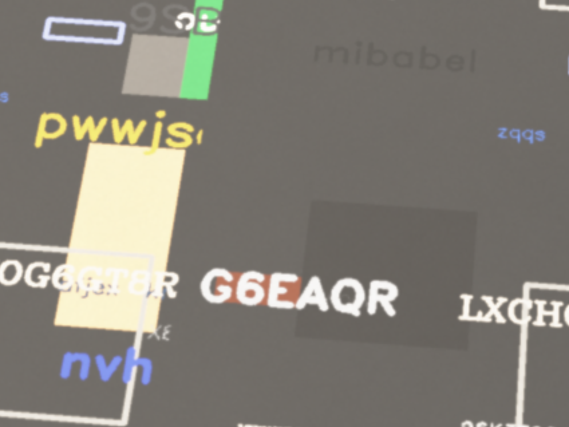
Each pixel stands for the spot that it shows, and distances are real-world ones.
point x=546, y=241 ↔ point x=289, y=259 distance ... 4 centimeters
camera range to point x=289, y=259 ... 35 centimeters
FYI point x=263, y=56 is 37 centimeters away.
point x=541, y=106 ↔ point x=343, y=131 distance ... 3 centimeters
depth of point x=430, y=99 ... 36 centimeters
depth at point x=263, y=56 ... 37 centimeters
